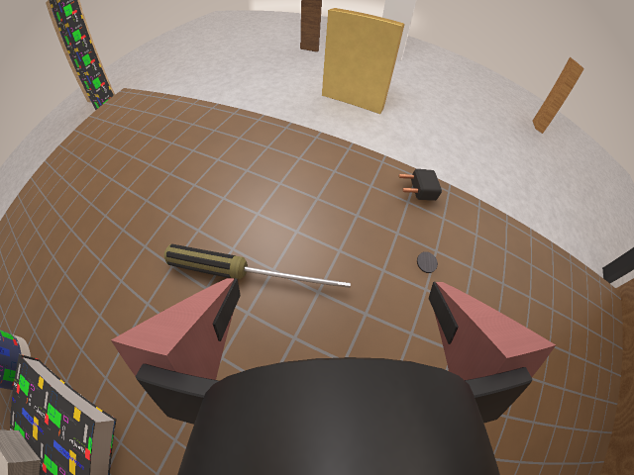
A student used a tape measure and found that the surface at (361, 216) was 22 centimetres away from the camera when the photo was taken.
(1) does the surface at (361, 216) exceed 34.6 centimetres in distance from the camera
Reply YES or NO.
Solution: NO
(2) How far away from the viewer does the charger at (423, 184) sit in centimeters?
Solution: 22.1 centimetres
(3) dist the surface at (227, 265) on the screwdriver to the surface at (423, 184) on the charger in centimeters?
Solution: 17.8 centimetres
